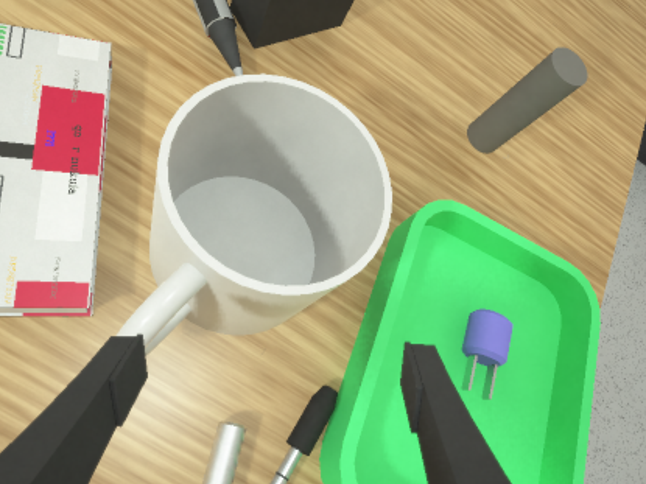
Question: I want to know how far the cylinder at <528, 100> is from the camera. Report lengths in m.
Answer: The cylinder at <528, 100> sits about 0.28 metres away.

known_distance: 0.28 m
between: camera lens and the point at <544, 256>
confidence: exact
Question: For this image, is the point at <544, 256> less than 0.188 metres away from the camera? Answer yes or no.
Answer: no

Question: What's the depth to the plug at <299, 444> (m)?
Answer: 0.215 metres from the camera.

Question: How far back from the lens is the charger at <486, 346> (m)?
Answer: The camera is 0.252 metres from the charger at <486, 346>.

